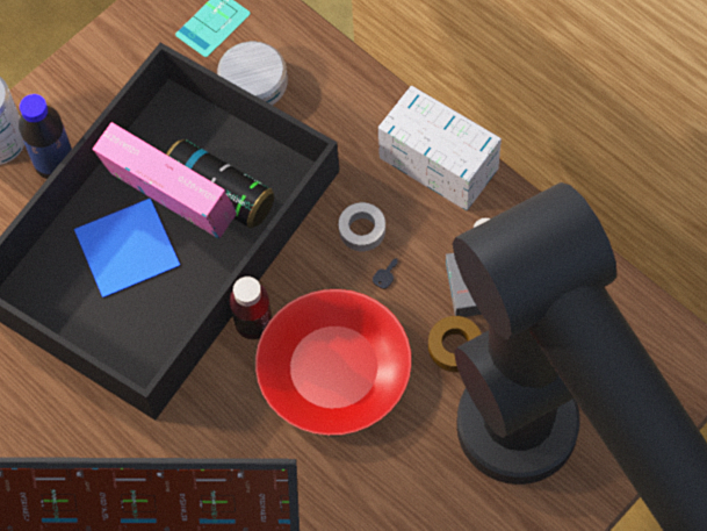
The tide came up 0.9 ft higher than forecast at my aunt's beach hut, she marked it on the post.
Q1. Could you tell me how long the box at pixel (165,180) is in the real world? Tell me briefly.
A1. Roughly 0.6 ft at its longest.

